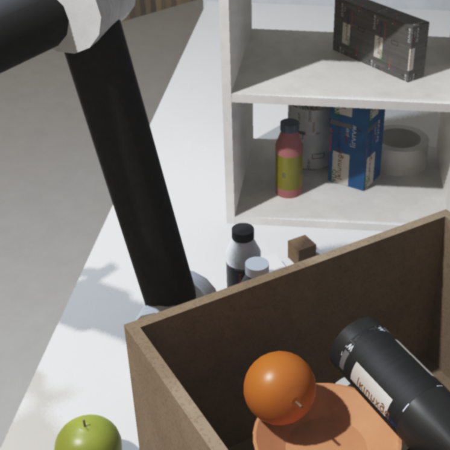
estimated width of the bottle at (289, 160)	0.04 metres
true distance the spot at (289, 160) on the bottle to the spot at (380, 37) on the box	0.24 metres
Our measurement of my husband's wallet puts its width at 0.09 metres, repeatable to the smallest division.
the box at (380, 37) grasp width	0.09 metres
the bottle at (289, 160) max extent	0.13 metres
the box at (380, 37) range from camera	1.27 metres
